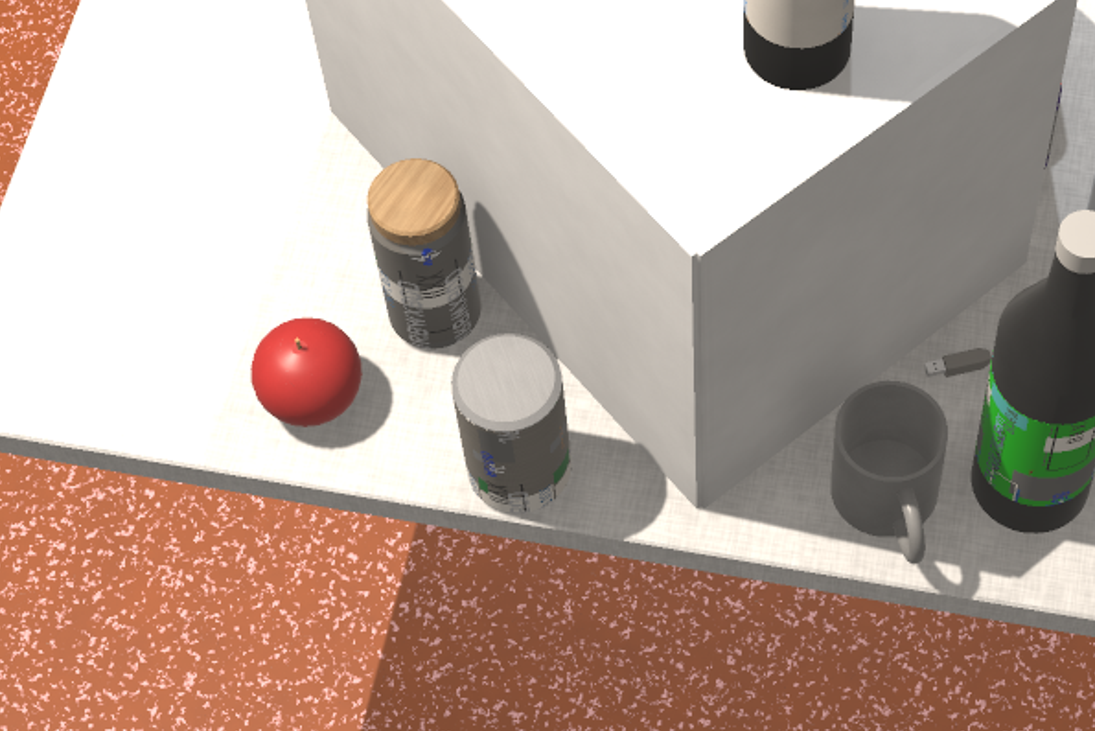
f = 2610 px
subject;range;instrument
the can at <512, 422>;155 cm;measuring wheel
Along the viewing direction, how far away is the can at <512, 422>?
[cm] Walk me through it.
Distance = 155.0 cm, as given
Answer: 155.0 cm
